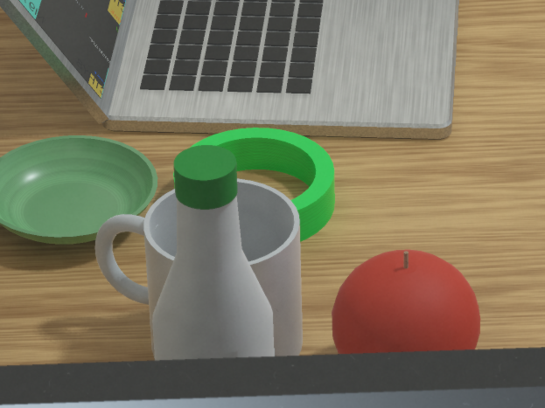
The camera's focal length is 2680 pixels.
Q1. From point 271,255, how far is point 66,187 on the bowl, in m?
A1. Approximately 0.24 m

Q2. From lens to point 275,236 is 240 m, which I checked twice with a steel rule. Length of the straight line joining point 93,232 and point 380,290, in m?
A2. Approximately 0.22 m

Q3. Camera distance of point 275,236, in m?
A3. About 1.53 m, going by the photo. Is 240 m a typo?

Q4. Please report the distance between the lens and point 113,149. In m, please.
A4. Approximately 1.67 m

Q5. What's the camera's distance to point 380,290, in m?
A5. Approximately 1.45 m

